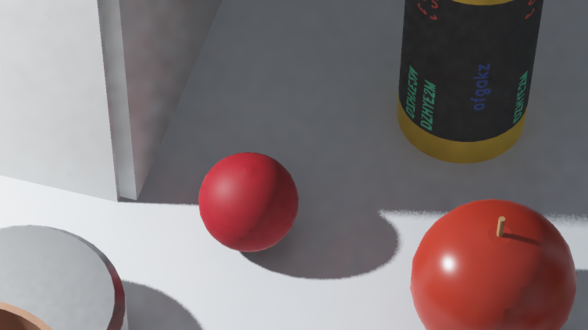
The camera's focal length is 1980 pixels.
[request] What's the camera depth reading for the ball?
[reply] around 82.6cm
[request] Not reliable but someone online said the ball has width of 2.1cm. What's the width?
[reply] around 4.2cm
